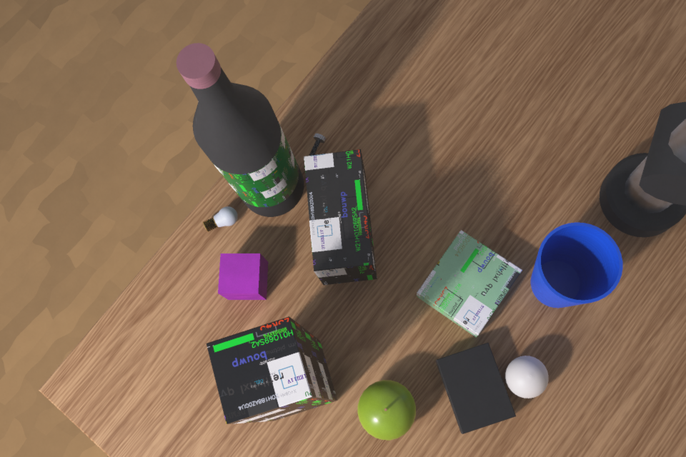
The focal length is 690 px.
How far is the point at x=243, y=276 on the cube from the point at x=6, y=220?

49 inches

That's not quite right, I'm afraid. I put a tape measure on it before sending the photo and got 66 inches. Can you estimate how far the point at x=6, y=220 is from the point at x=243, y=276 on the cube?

66 inches

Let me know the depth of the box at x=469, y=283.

39 inches

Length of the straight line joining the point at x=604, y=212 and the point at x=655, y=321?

7 inches

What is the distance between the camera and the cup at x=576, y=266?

40 inches

